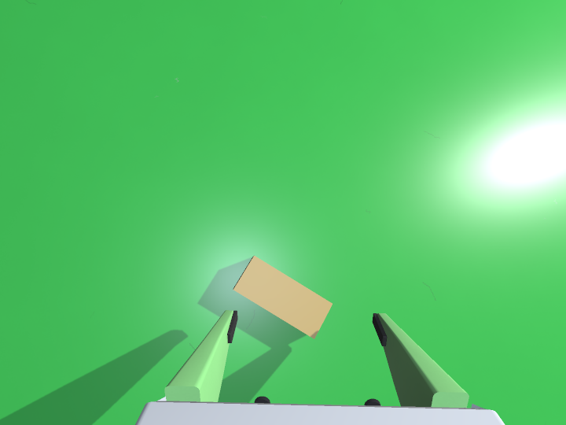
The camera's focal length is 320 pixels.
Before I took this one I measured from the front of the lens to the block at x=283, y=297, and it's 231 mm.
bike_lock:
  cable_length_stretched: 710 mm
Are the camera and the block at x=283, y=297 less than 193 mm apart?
No
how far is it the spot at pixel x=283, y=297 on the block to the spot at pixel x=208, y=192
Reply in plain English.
I get 101 mm.
